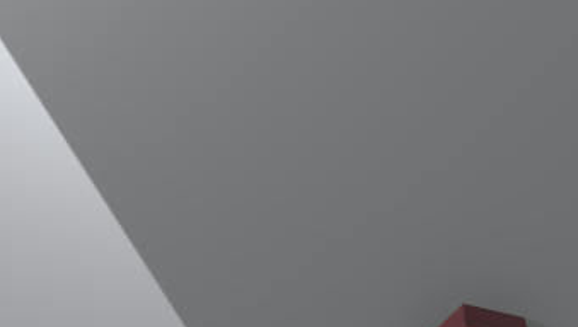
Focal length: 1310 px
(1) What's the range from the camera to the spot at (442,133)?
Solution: I'd estimate 181 millimetres.
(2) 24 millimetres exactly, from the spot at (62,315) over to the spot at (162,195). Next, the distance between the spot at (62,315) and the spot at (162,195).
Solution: The stated value is 24 millimetres.
